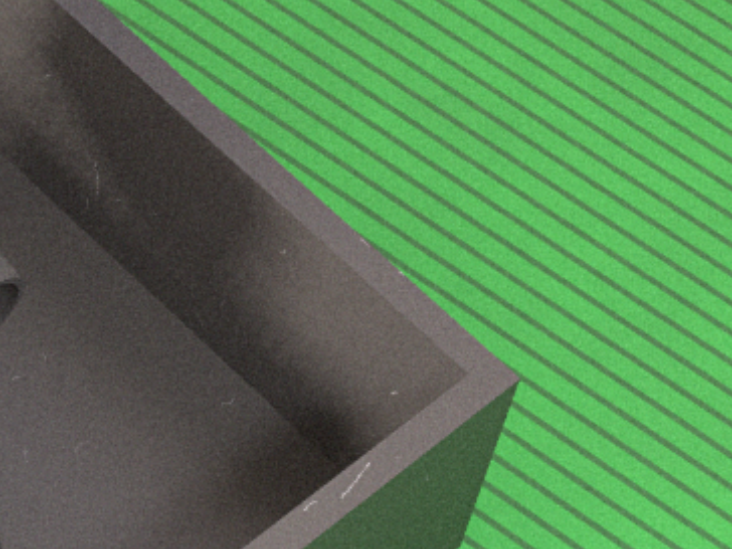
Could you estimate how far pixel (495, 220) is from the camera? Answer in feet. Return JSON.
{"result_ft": 4.4}
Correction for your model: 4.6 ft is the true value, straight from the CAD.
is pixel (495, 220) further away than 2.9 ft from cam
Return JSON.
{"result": true}
